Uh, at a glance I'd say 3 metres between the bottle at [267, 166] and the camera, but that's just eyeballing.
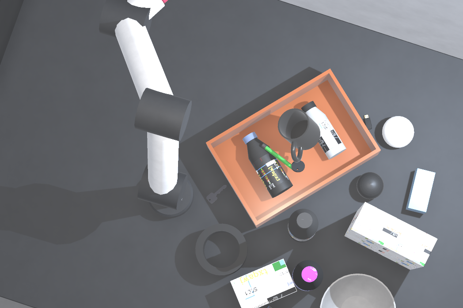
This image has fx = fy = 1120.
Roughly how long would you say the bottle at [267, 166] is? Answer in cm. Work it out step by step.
Depth ≈ 232.0 cm
Endpoints: (248, 134), (283, 192)
Apparent size = √((283 - 248)² + (192 - 134)²) = 68 px
Physical size = depth × apparent size / focal length = 232.0 × 68 / 1120 = 14.1 cm
